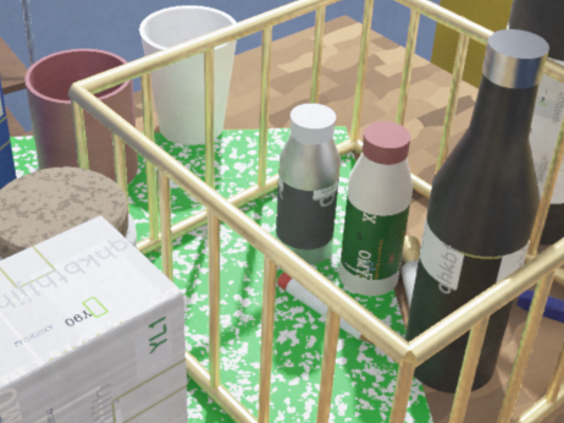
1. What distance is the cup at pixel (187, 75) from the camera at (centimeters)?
73.8
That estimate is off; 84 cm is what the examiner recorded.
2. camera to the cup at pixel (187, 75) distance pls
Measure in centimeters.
84
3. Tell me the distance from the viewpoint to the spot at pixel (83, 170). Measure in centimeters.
57.5
